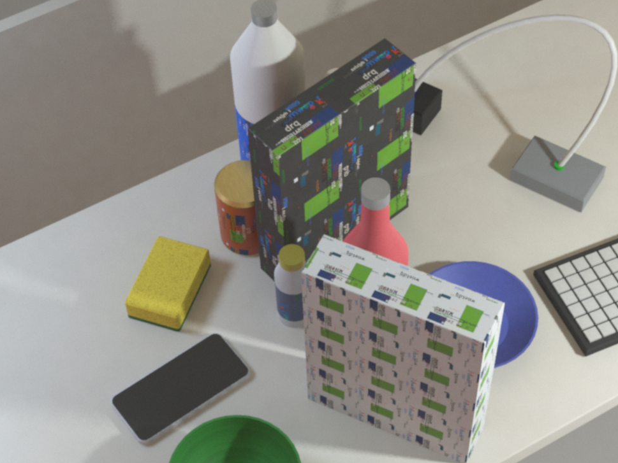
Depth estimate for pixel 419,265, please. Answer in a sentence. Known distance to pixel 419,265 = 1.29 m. It's 1.29 m.
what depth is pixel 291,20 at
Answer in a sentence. That's 1.59 m.
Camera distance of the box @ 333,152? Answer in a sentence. It's 1.16 m away.
